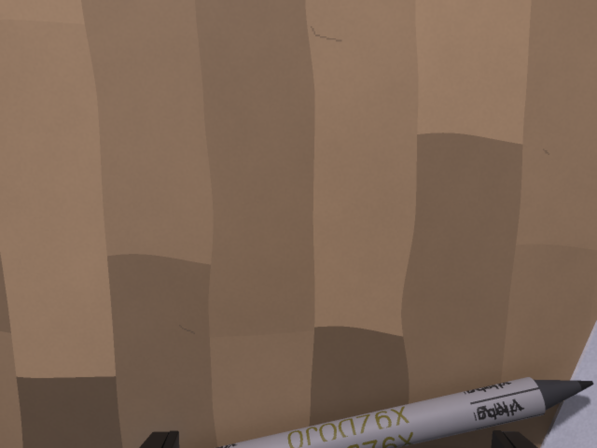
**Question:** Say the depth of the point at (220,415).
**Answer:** 5 inches

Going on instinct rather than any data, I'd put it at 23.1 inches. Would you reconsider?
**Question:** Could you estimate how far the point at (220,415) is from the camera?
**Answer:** 5 inches

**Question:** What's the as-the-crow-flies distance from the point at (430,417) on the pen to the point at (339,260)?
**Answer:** 1.8 inches

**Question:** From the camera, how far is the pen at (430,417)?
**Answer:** 4.7 inches

